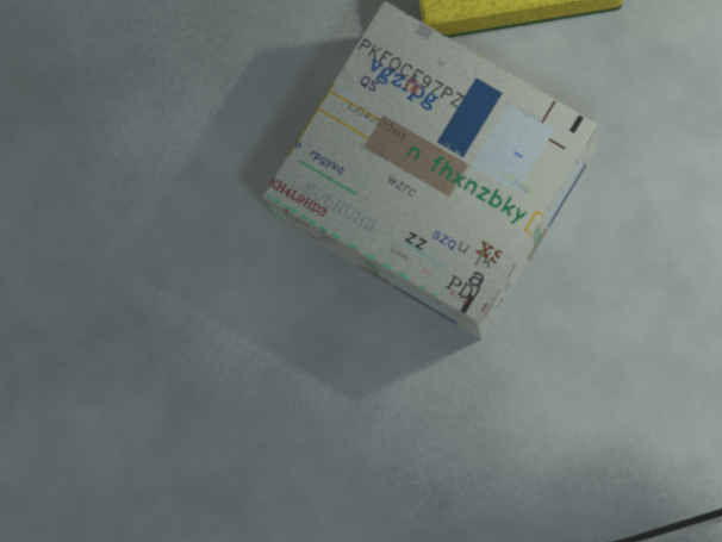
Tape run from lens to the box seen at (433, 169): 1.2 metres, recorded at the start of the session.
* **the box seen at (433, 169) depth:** 1.2 metres
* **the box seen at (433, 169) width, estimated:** 0.12 metres
